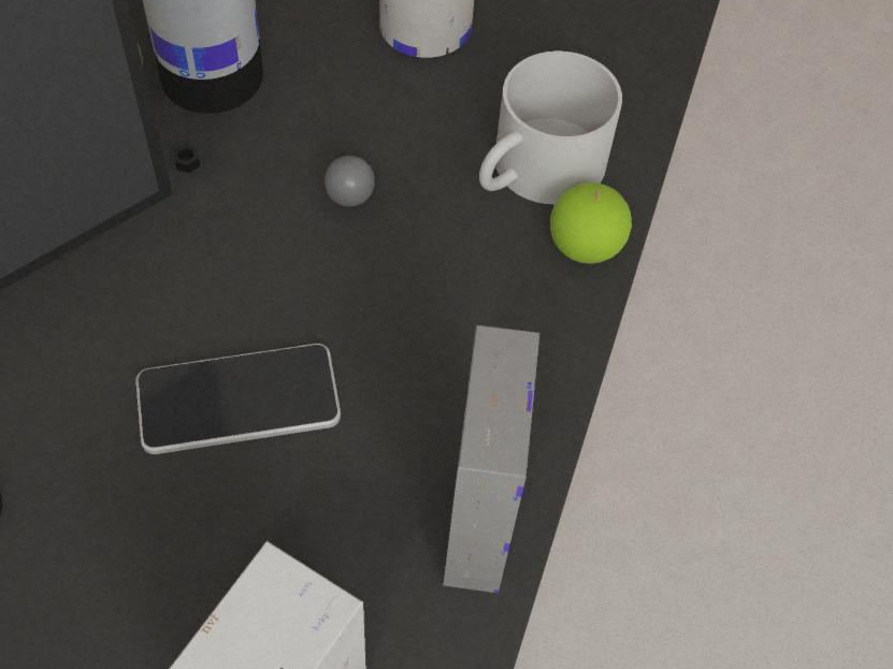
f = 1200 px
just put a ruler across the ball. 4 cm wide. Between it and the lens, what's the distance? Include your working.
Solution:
True size ~ 4.0 cm, as given
Edge pixels: (325, 180), (374, 180)
Apparent size = 374 - 325 = 49 px
Distance from the camera = focal length * true size / apparent size = 1200 * 4.0 / 49 = 98.0 cm
